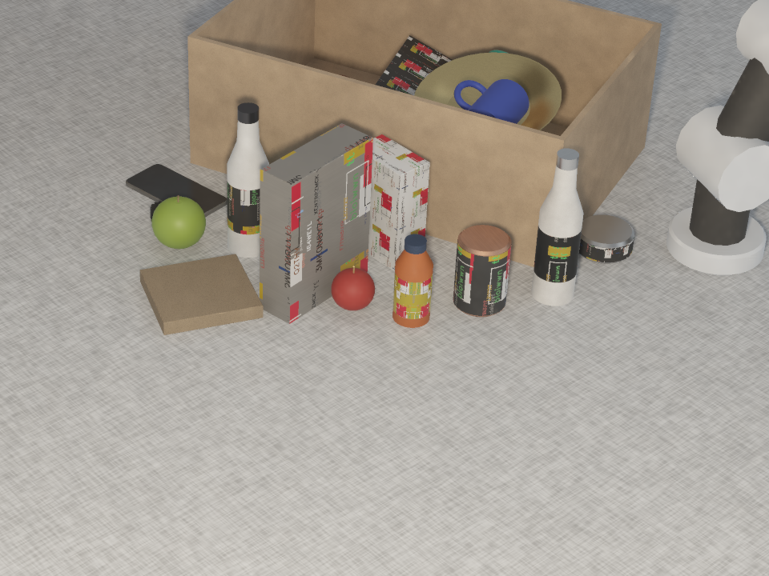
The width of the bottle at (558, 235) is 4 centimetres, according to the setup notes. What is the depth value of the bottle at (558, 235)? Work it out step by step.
Physical span ≈ 4.0 cm (as stated)
Edge pixels: (538, 224), (581, 229)
Apparent span = sqrt((581 - 538)^2 + (229 - 224)^2) = 43 px
Focal length ≈ 1930 px
Depth = focal length * physical span / apparent span = 1930 * 4.0 / 43 = 179.5 cm
